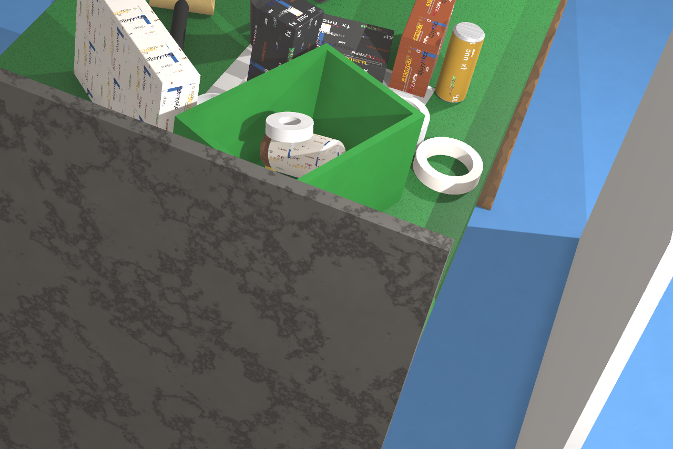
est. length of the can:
0.14 m
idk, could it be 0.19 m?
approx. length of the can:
0.14 m
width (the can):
0.05 m
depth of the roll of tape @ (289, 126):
1.77 m
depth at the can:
2.06 m
